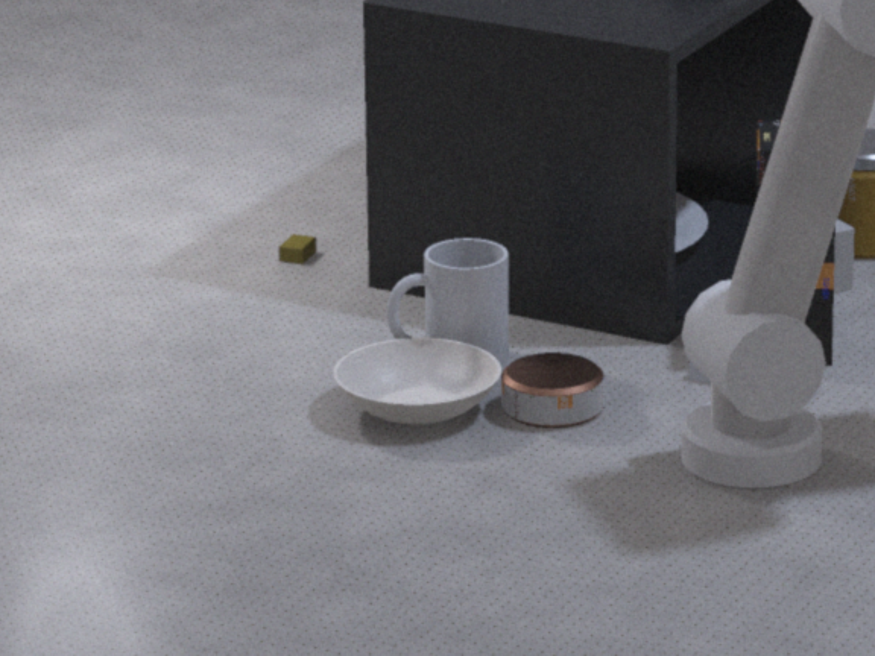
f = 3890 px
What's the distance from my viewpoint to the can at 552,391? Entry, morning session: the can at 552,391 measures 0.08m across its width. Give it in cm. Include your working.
Actual size ≈ 8.0 cm (from the question)
Opposite edges: (502, 390), (603, 390)
Size in the image = 603 - 502 = 101 px
Depth = focal length × actual size / size in the image = 3890 × 8.0 / 101 = 308.1 cm
